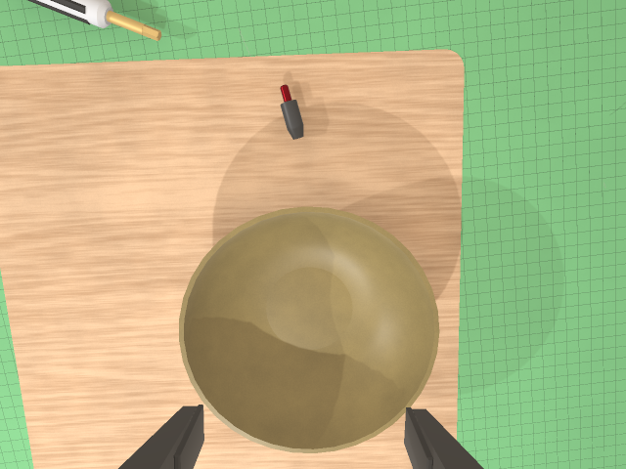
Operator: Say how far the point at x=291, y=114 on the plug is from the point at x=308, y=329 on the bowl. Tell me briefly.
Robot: Approximately 14.9 cm.
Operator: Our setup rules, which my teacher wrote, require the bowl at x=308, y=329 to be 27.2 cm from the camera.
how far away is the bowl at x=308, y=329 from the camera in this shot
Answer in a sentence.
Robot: It's roughly 28.7 cm from the lens.
